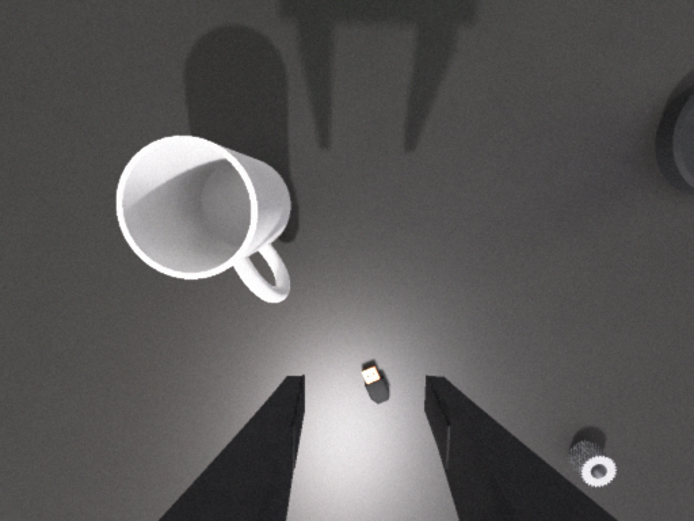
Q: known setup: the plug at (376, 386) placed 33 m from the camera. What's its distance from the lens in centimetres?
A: About 33 centimetres, going by the photo. Is 33 m a typo?
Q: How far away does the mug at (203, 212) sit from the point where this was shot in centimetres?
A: Maybe 31.2 centimetres.
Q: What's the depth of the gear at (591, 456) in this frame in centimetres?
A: Somewhere near 32.5 centimetres.
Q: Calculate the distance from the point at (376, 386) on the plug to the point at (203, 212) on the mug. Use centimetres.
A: 20.1 centimetres or so.
